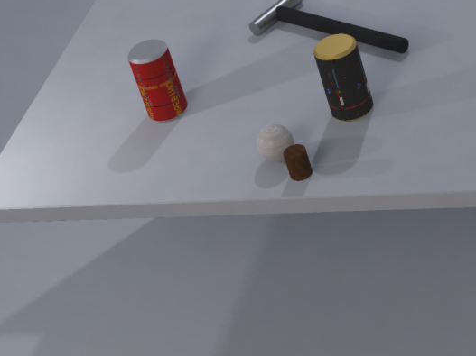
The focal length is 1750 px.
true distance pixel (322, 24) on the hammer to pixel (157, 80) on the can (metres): 0.31
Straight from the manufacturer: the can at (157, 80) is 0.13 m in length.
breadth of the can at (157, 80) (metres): 0.06
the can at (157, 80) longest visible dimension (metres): 0.13
